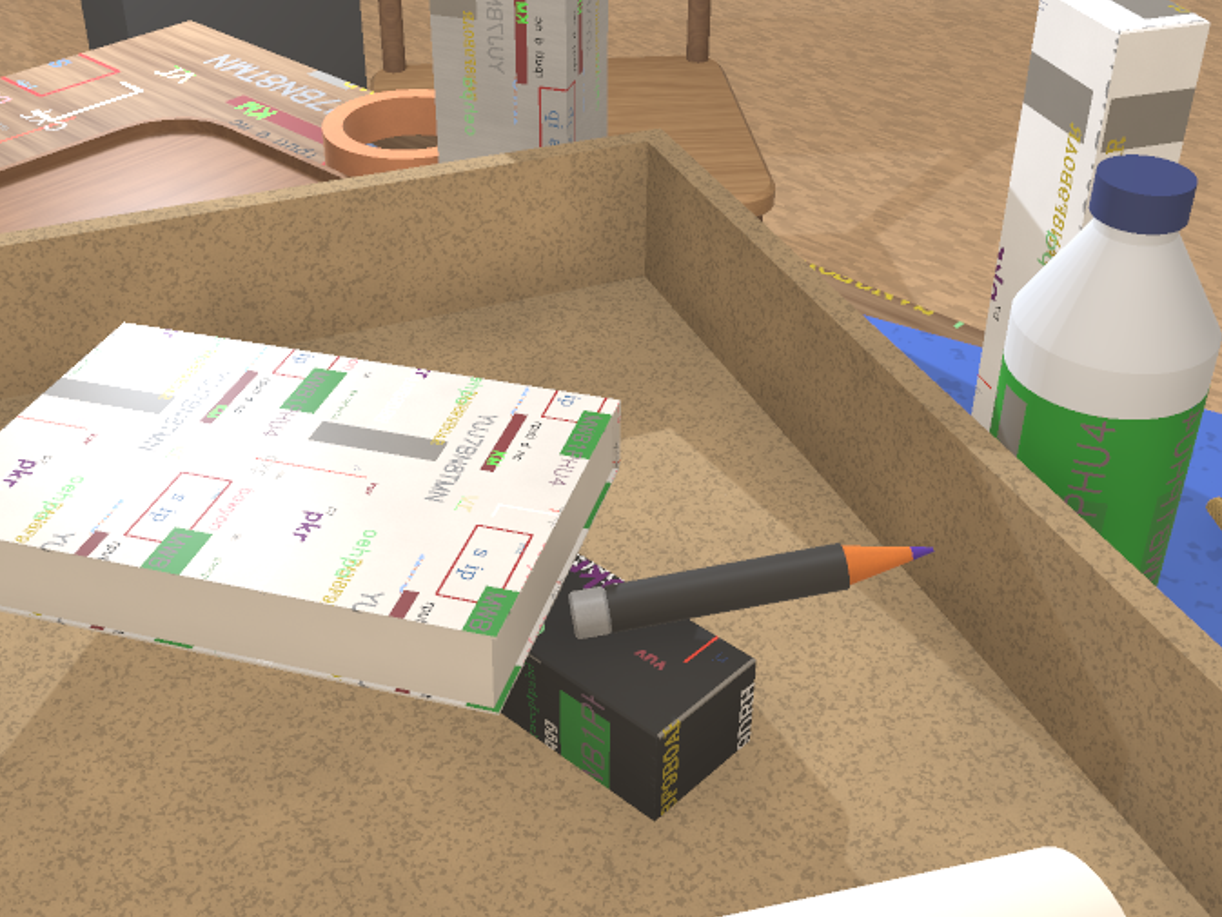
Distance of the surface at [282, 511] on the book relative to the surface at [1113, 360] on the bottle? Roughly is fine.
approx 10 in
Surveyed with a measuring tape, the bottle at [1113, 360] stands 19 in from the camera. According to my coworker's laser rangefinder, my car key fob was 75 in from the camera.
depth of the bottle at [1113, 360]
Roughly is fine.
According to the information above, 19 in.
